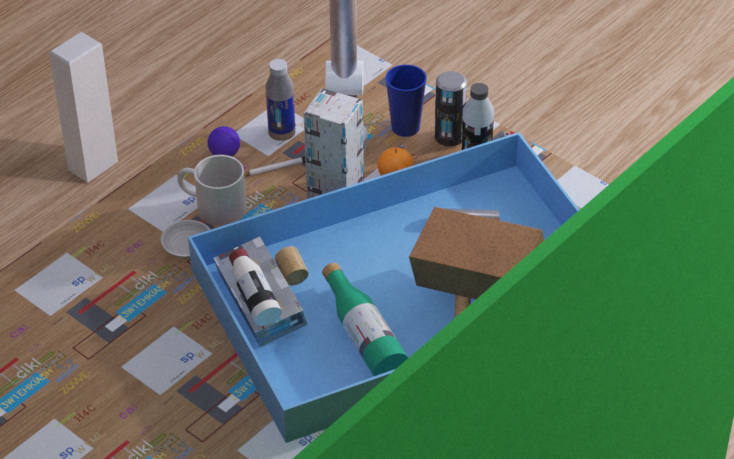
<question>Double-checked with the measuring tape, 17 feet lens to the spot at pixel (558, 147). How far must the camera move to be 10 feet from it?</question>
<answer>7 feet</answer>
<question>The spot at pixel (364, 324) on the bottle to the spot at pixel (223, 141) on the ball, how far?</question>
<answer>roughly 2 feet</answer>
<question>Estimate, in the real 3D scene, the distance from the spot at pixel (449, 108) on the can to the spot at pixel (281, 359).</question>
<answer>roughly 2 feet</answer>
